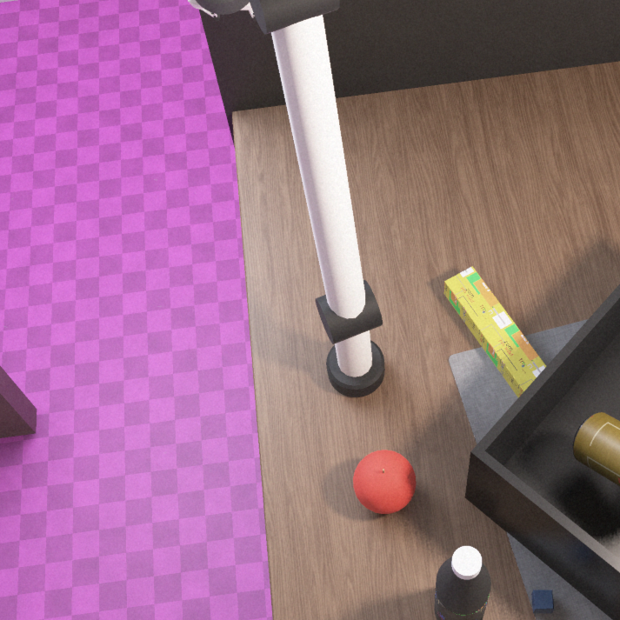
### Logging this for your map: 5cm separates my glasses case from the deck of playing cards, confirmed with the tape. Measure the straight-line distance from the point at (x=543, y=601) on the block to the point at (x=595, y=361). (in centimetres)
33.5cm.

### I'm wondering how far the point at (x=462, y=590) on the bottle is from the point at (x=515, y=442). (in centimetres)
25.1cm.

